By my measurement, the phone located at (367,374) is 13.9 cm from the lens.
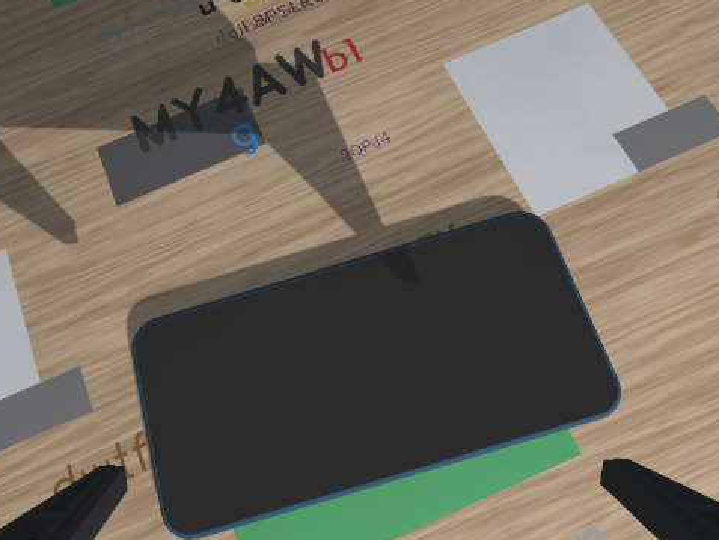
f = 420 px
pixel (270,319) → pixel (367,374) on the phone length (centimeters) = 3.8
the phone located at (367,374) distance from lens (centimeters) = 13.9
